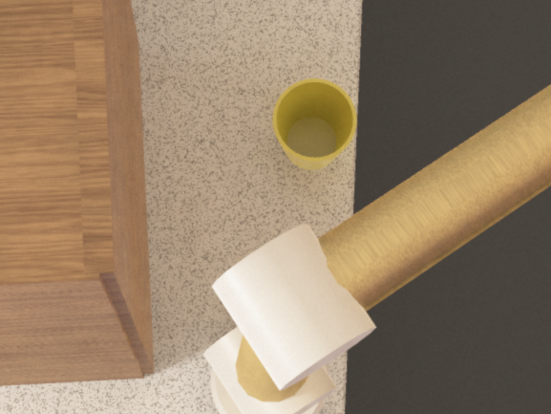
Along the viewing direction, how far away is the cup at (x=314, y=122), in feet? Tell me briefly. The cup at (x=314, y=122) has a depth from the camera of 6.8 feet.
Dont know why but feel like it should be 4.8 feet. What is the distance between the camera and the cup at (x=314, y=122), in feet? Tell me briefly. The distance between the lens and the cup at (x=314, y=122) is 6.8 feet.
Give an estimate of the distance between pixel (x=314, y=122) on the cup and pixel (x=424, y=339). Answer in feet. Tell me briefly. Going straight from pixel (x=314, y=122) on the cup to pixel (x=424, y=339) covers 2.3 feet.
